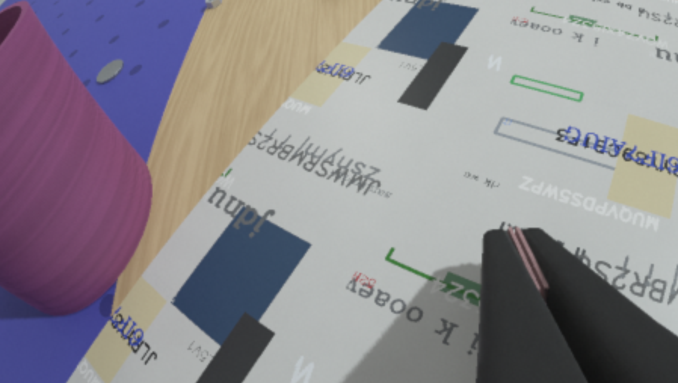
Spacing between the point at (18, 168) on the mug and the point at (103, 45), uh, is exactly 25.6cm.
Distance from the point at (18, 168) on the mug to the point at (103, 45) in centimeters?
25.6

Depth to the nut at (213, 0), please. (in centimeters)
30.3

